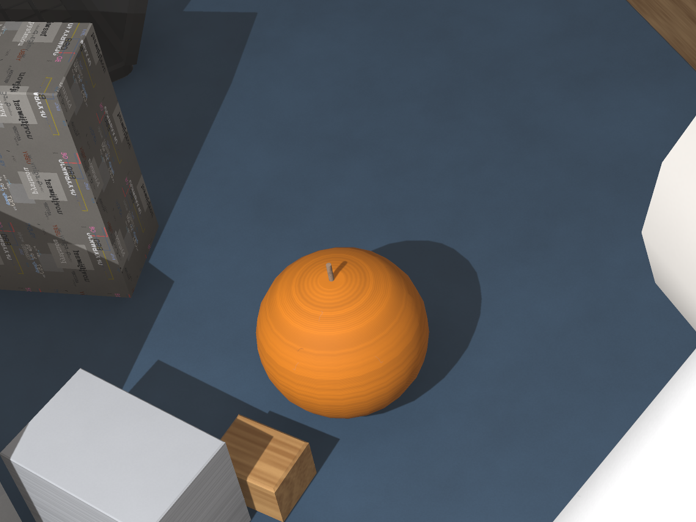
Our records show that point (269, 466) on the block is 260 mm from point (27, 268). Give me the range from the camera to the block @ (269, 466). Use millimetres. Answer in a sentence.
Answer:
The block @ (269, 466) has a depth from the camera of 831 mm.
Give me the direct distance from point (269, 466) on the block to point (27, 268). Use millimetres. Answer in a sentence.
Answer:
From point (269, 466) on the block to point (27, 268) it is 260 mm.
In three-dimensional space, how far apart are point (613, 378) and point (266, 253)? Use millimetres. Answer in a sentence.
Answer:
Point (613, 378) and point (266, 253) are 264 mm apart.
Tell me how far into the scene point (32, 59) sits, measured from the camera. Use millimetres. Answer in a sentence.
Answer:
In camera coordinates, point (32, 59) has a depth of 875 mm.
